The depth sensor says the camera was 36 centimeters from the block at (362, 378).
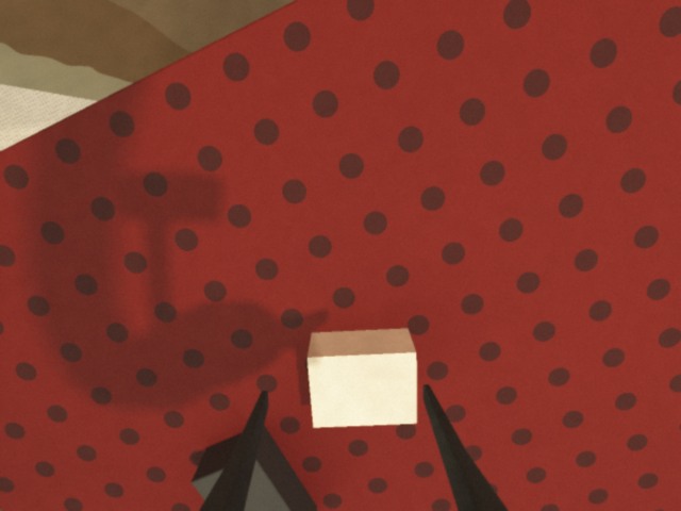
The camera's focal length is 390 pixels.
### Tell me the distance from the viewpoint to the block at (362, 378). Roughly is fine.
36 centimeters

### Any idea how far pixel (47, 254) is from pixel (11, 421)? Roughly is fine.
21 centimeters

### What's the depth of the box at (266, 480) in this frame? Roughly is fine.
39 centimeters

